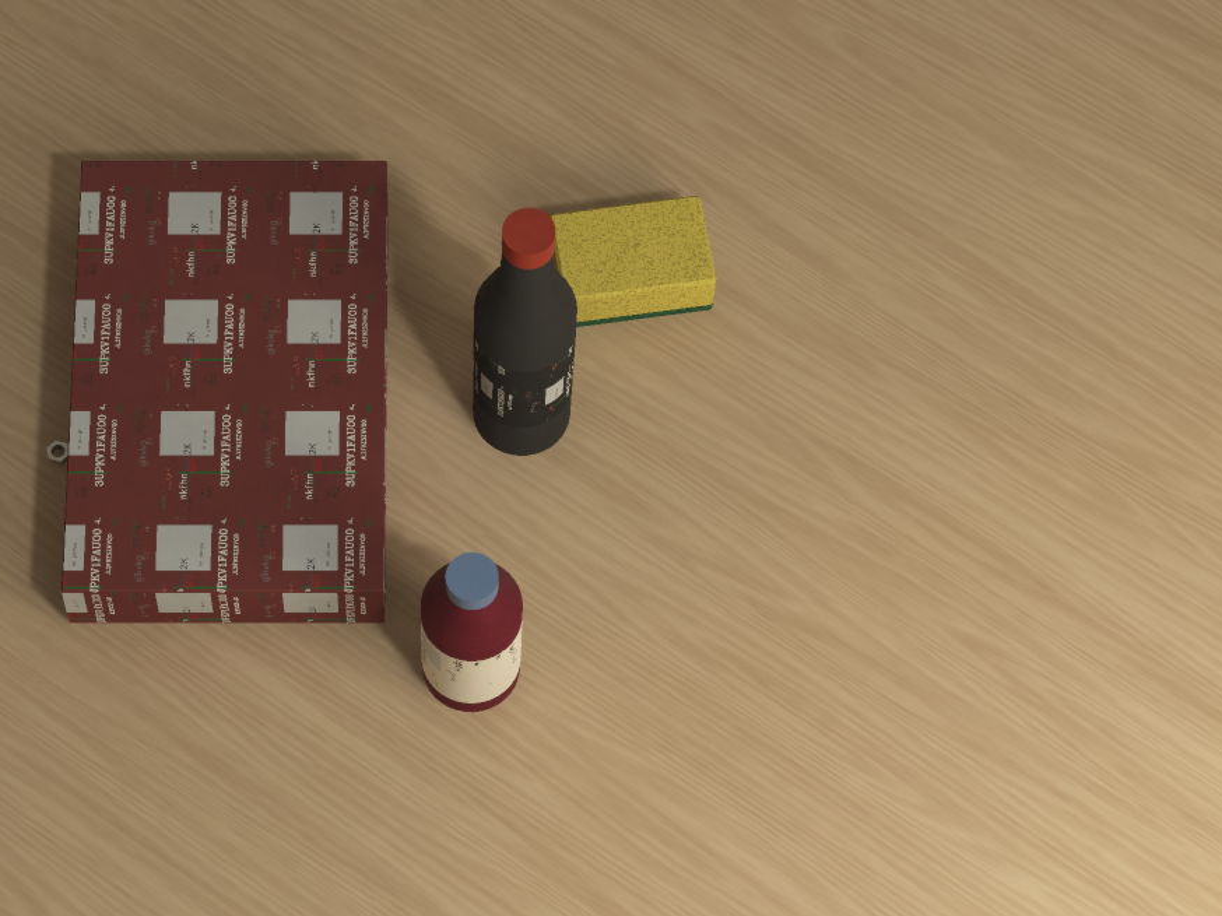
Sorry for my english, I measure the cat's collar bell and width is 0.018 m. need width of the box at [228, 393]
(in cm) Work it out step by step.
Distance from the camera ≈ 218.6 cm
Edge pixels: (72, 390), (385, 393)
Apparent size = √((385 − 72)² + (393 − 390)²) = 313 px
Focal length ≈ 3630 px
Actual size = distance from the camera × apparent size ÷ focal length = 218.6 × 313 ÷ 3630 = 18.8 cm
